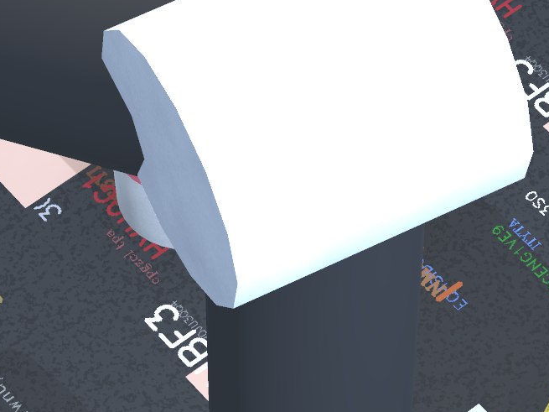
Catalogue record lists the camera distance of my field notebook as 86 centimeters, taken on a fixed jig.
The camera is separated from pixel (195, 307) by 159.1 centimeters.
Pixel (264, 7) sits 101.7 centimeters from the camera.
